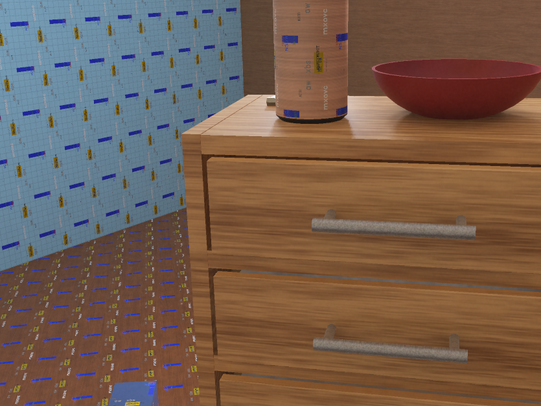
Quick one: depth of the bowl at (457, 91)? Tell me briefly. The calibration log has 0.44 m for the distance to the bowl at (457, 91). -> Depth: 0.44 m.
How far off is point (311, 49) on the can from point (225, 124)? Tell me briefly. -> It comes to 0.075 m.
